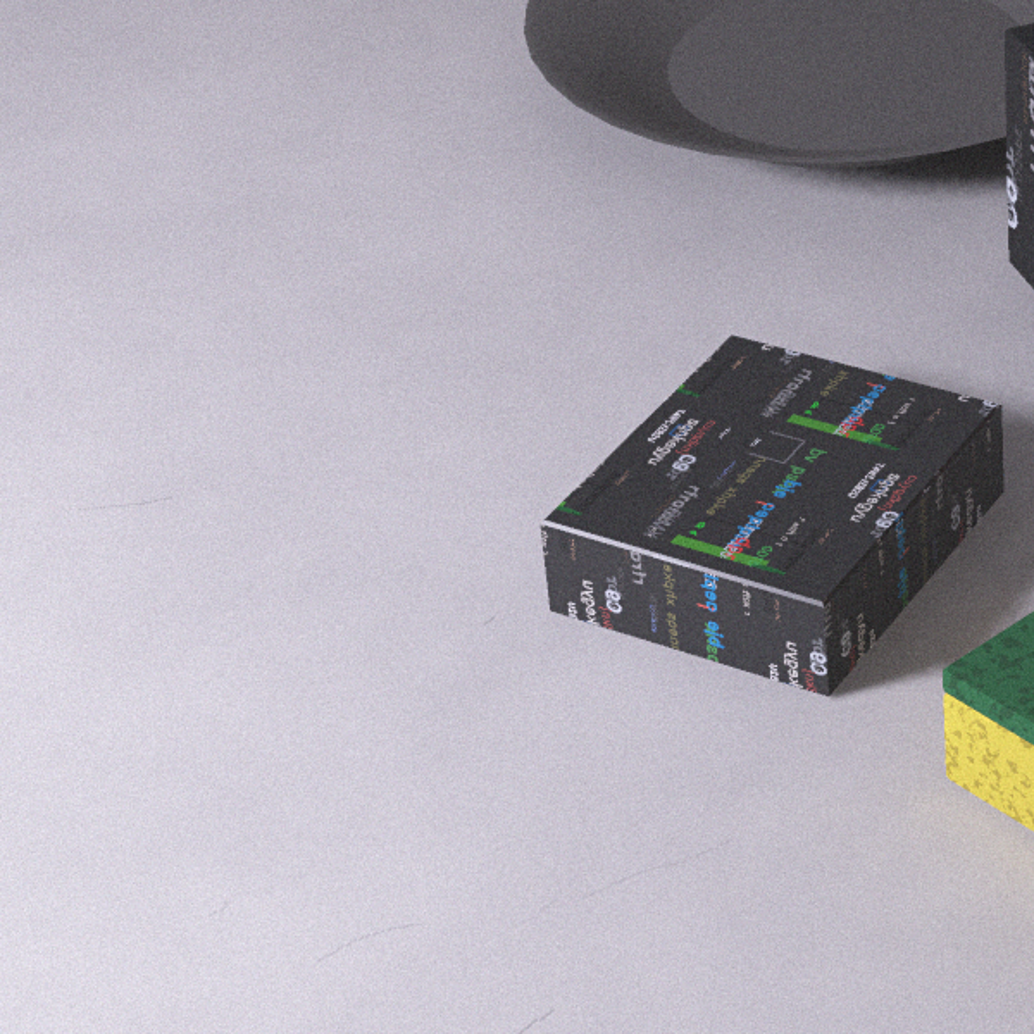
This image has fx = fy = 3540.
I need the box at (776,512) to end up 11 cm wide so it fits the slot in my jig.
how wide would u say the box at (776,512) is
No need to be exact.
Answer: 8 cm
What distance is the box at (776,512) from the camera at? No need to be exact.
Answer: 83 cm
